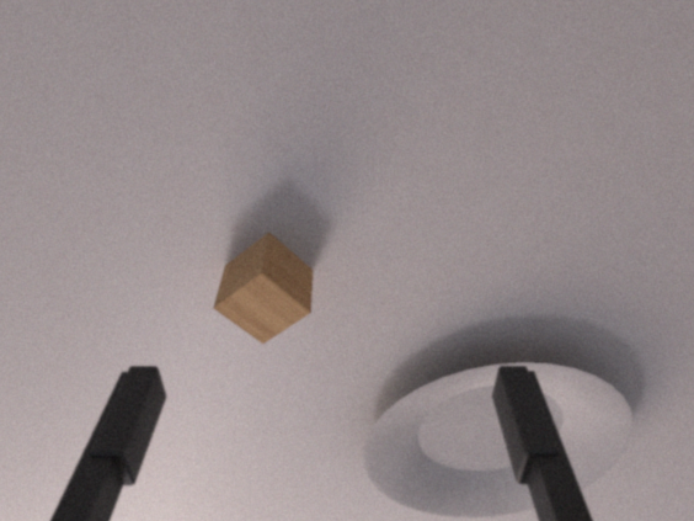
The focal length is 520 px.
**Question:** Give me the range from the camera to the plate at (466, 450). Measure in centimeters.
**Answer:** 32.1 centimetres

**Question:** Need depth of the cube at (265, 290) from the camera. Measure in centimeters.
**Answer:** 20.7 centimetres

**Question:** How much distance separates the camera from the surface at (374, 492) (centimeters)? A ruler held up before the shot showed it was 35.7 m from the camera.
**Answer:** I think there's been a mix-up: it looks like 35.7 centimetres, not 35.7 m.

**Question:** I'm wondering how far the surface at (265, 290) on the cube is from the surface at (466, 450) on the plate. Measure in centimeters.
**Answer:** 18.9 centimetres

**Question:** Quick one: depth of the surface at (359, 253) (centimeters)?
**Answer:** 23.2 centimetres

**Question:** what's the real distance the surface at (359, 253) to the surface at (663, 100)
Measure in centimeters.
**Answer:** 13.2 centimetres

